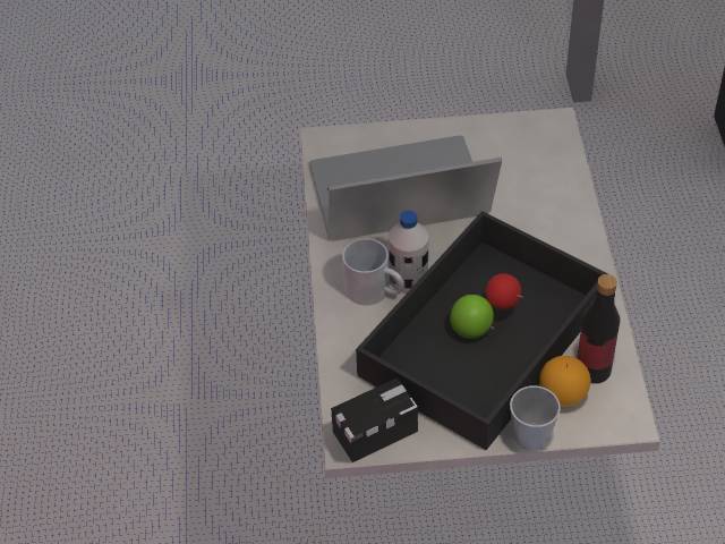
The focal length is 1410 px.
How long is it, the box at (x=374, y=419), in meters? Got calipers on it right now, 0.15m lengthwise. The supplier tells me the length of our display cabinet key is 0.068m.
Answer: 0.15m
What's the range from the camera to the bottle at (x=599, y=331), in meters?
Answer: about 2.51m
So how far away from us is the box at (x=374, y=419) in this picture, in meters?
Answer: about 2.5m
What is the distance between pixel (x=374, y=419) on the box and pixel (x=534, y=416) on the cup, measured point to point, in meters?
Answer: about 0.3m
